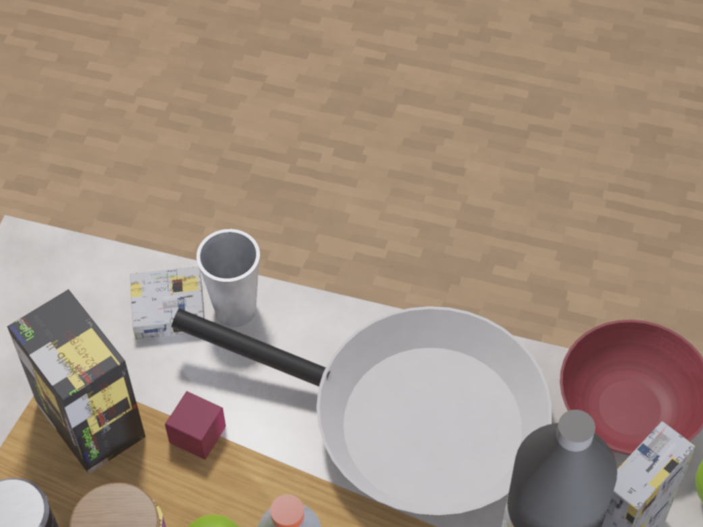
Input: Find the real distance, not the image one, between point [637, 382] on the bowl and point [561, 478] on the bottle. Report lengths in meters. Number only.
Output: 0.37
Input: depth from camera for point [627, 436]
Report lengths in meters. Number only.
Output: 1.55
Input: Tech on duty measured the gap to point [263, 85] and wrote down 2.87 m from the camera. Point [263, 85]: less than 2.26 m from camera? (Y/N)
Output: N
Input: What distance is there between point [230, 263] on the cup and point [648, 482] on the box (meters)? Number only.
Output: 0.51
